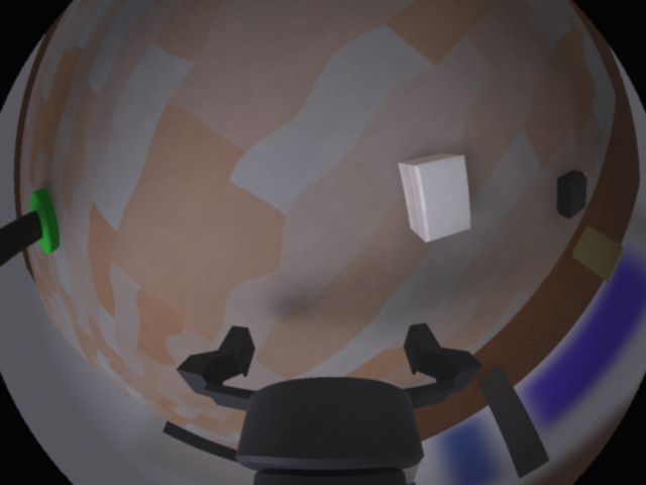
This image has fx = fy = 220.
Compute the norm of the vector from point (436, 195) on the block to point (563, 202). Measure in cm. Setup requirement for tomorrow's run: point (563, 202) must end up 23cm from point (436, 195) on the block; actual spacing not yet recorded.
~16.3cm
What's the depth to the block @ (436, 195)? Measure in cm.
~9.2cm
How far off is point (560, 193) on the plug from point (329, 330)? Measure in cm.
~24.3cm
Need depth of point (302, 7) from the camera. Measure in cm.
~7.1cm
